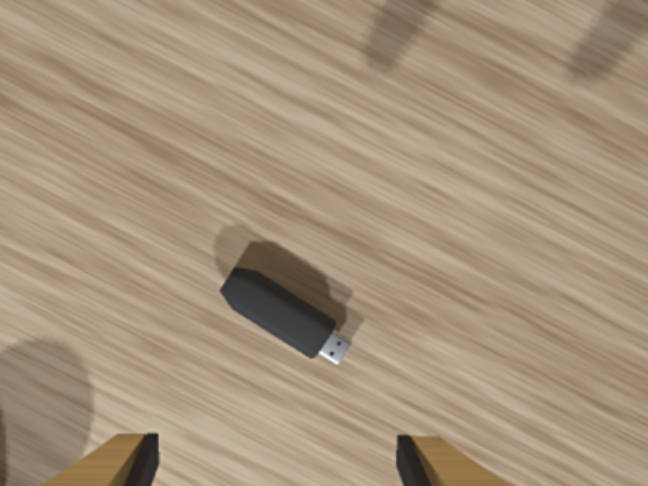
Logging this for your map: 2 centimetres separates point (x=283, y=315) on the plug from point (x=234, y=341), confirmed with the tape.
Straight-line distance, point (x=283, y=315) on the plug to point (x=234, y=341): 2 centimetres.
